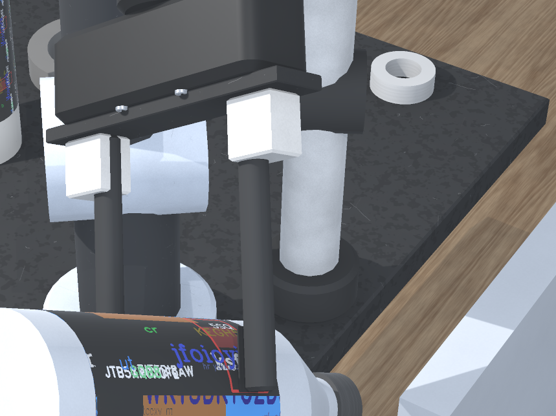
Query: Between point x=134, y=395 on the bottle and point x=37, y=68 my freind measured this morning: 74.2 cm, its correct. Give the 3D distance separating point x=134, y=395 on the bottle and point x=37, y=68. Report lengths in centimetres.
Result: 74.2 cm
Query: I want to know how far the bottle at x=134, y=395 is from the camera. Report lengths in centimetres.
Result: Approximately 45.2 cm
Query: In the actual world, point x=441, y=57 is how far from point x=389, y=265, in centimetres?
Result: Approximately 163.6 cm
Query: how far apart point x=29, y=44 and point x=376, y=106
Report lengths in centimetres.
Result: Approximately 27.2 cm
